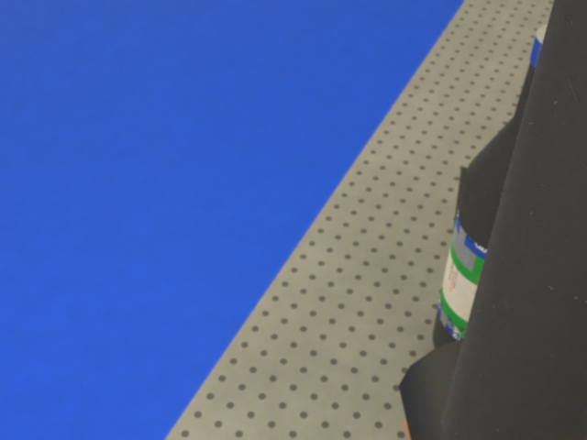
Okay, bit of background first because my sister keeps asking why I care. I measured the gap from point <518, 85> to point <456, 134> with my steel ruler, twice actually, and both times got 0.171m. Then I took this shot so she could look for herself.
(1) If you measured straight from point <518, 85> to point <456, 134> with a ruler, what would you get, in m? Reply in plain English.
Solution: 0.171m
